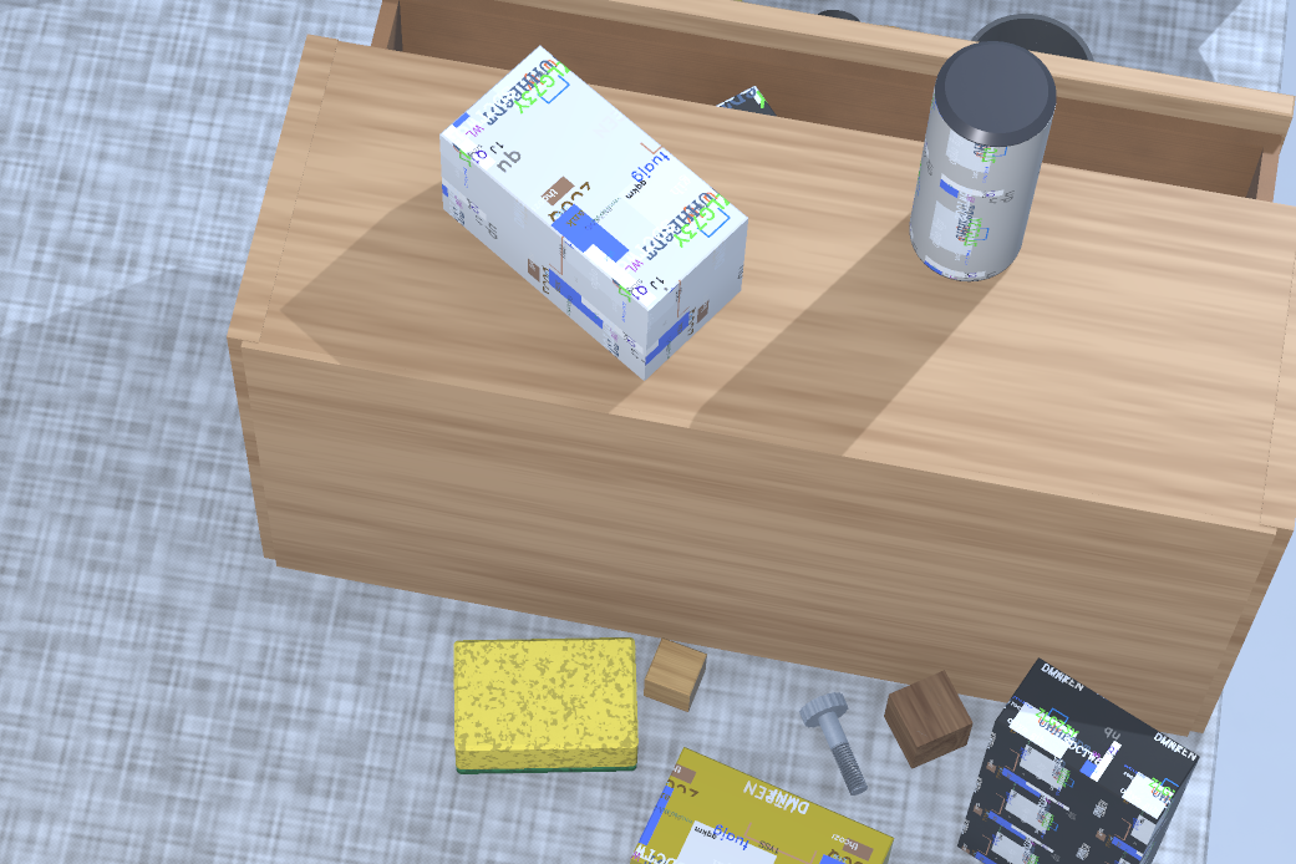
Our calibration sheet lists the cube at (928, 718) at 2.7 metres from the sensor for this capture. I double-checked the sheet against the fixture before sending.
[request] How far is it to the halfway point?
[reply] 1.35 metres
